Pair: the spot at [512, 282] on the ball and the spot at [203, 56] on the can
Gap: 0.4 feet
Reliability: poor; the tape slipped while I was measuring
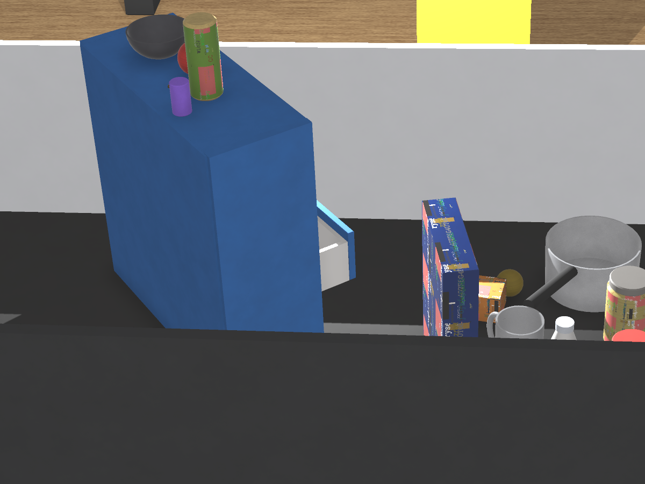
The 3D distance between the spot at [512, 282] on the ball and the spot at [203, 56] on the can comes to 2.4 feet.
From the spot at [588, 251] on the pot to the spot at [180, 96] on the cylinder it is 2.9 feet.
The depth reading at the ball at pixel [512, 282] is 9 feet.
